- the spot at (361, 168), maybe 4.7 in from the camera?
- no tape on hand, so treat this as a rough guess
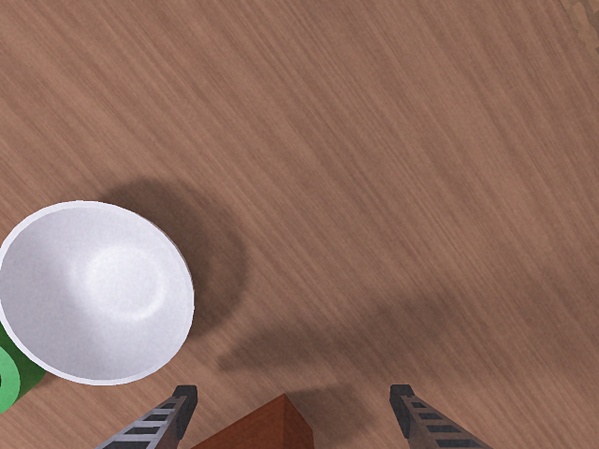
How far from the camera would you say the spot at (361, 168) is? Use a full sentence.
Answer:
The camera sees the spot at (361, 168) at a depth of 6.5 in.
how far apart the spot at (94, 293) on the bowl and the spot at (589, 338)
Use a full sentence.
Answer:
Measured in 3D, the distance from the spot at (94, 293) on the bowl to the spot at (589, 338) is 11.9 in.
